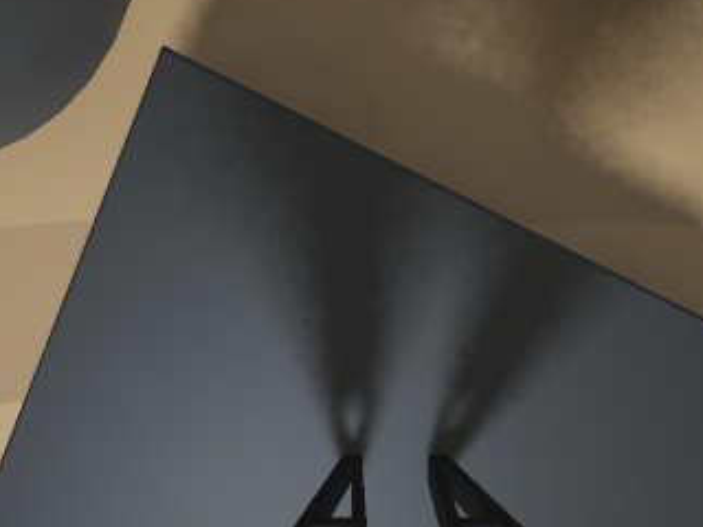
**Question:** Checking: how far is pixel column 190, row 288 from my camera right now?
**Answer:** roughly 102 millimetres

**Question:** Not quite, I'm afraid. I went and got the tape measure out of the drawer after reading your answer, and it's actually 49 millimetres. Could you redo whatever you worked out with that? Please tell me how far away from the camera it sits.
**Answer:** 49 millimetres

